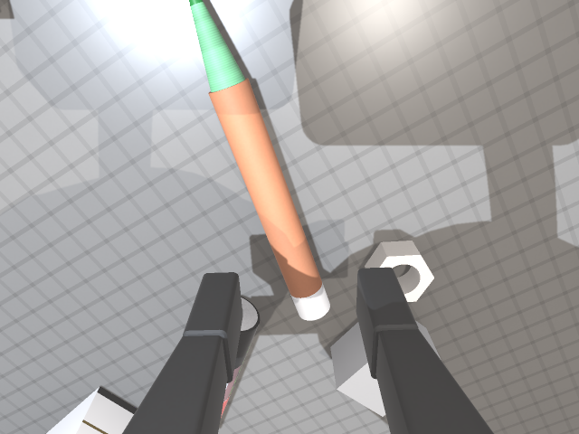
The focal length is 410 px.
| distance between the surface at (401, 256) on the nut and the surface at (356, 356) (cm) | 4.2 |
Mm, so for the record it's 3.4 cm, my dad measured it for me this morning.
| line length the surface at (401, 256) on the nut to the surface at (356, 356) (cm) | 3.4 |
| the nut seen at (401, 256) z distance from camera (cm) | 11.1 |
